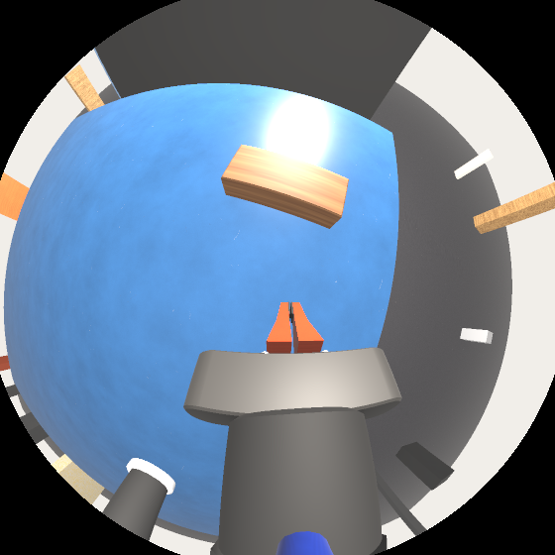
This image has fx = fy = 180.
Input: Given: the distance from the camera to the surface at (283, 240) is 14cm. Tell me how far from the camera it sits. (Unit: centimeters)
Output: 14
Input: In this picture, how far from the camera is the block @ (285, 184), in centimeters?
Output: 11.7
